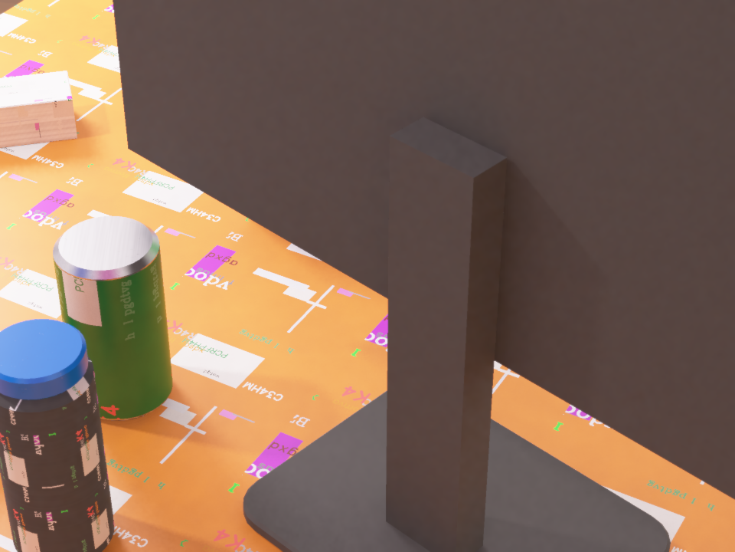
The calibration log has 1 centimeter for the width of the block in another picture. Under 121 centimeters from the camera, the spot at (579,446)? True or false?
True
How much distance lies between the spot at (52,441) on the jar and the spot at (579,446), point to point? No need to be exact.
The direct distance between the spot at (52,441) on the jar and the spot at (579,446) works out to 34 centimeters.
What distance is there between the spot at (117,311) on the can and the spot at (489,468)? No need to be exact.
A straight line from the spot at (117,311) on the can to the spot at (489,468) would be 25 centimeters long.
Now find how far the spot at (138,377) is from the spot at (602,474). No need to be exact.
From the spot at (602,474) to the spot at (138,377) it is 30 centimeters.
